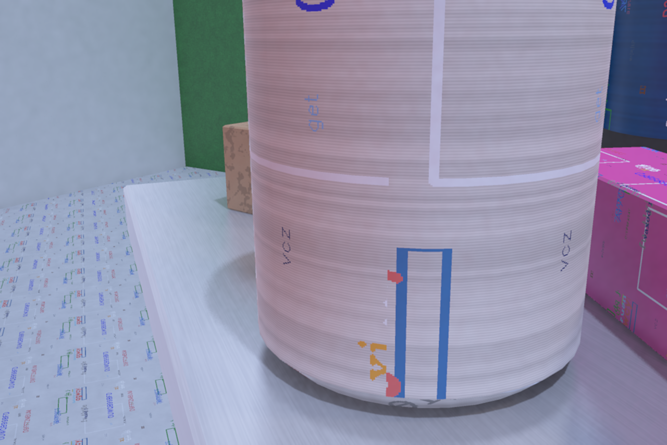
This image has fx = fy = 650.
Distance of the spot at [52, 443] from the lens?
Around 1460 mm

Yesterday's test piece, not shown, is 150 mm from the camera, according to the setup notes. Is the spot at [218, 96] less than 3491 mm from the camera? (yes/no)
No

